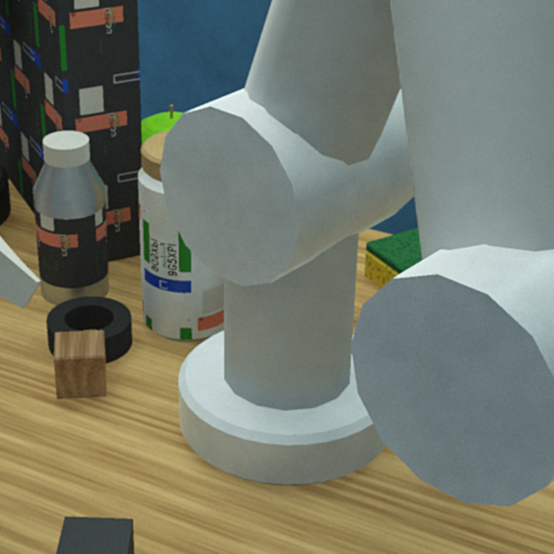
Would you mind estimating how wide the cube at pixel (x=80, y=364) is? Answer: 3 centimetres
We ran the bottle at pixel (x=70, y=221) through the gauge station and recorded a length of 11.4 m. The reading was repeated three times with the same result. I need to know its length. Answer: I think there's been a mix-up: it looks like 11.4 centimetres, not 11.4 m.
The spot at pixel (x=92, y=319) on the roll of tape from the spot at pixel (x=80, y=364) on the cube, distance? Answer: 8.1 centimetres
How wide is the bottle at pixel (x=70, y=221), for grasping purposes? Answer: 4.6 centimetres
